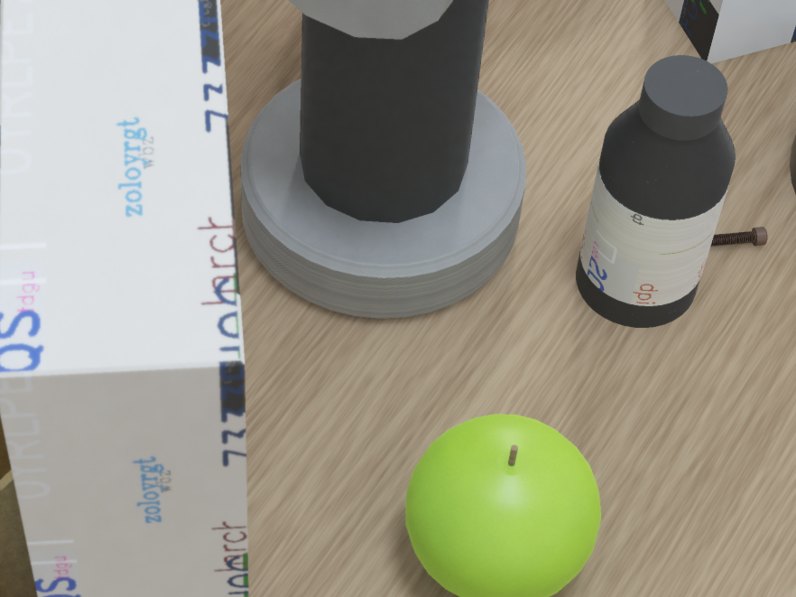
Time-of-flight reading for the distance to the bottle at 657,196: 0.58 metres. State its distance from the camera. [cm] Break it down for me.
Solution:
Distance from the camera ≈ 58.0 cm (as stated)
No estimate is needed, so the answer is 58.0 cm.
